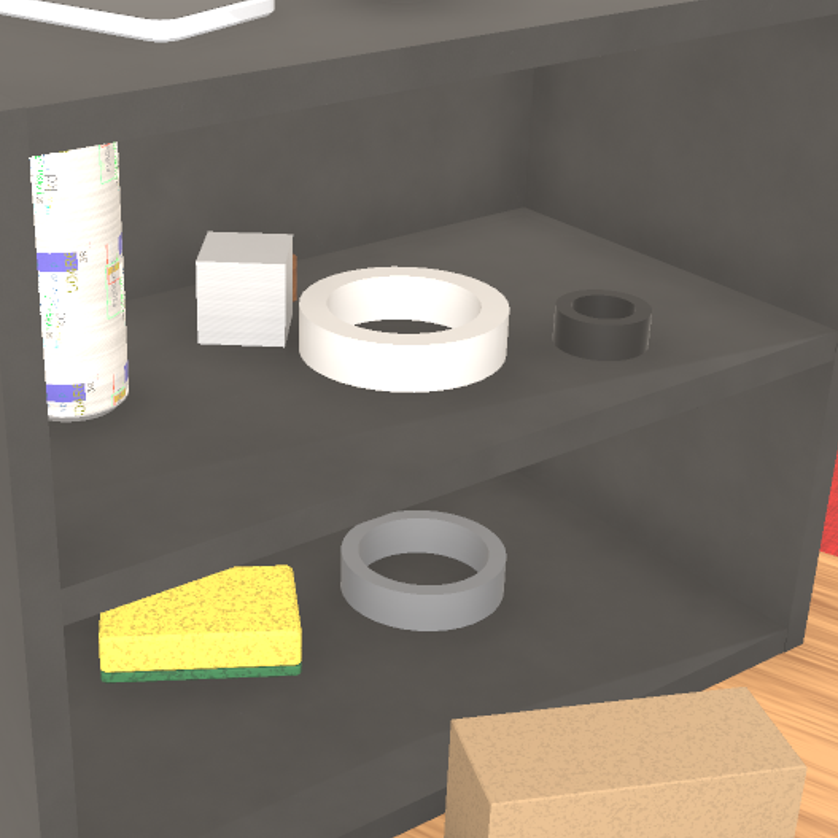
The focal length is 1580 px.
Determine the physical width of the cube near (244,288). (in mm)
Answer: Approximately 46 mm.
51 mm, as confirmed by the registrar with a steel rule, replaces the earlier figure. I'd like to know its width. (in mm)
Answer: 51 mm.
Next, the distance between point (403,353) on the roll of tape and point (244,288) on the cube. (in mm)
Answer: Approximately 103 mm.
